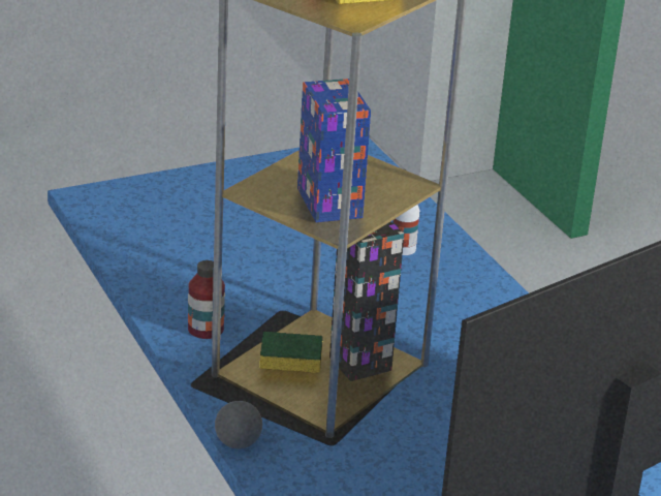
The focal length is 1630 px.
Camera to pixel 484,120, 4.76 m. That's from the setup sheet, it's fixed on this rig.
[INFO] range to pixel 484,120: 4.76 m
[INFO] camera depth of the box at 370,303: 2.36 m
